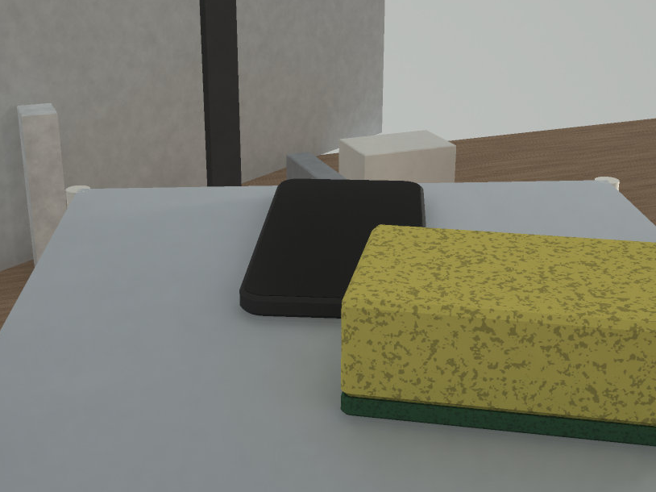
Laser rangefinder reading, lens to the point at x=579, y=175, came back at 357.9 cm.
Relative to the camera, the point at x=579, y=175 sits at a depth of 357.9 cm.
